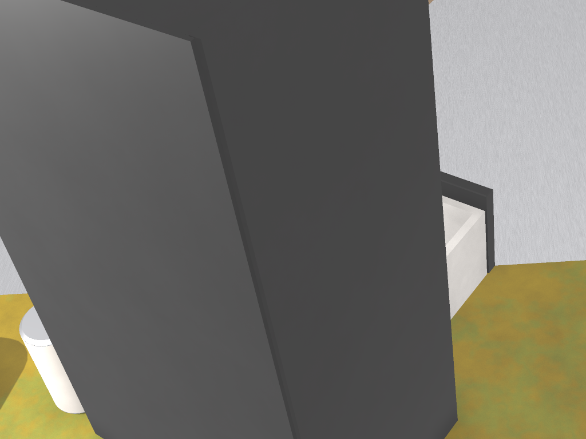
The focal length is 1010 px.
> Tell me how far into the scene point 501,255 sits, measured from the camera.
2207 millimetres
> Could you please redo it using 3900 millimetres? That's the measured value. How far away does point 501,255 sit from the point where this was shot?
3900 millimetres
